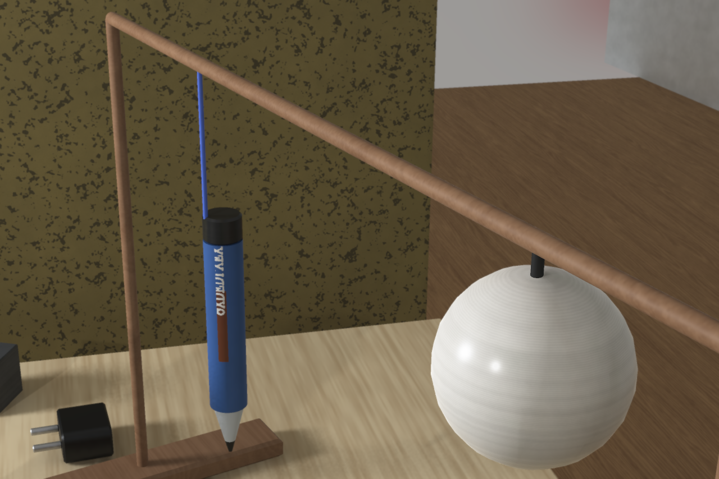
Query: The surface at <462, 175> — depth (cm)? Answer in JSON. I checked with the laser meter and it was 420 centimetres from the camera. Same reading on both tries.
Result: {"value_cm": 420}
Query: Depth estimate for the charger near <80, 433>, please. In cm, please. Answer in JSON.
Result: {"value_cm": 69.1}
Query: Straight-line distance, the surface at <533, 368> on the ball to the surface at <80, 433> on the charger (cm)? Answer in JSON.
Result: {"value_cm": 45.3}
